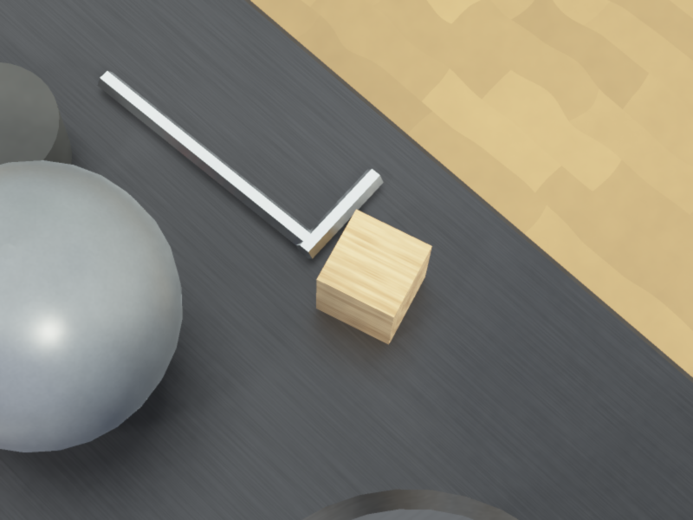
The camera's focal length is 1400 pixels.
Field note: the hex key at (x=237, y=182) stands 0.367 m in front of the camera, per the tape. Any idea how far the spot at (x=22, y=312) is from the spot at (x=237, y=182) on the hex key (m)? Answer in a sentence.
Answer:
The direct distance between the spot at (x=237, y=182) on the hex key and the spot at (x=22, y=312) works out to 0.092 m.
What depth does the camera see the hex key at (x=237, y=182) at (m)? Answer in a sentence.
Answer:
The depth of the hex key at (x=237, y=182) is 0.367 m.
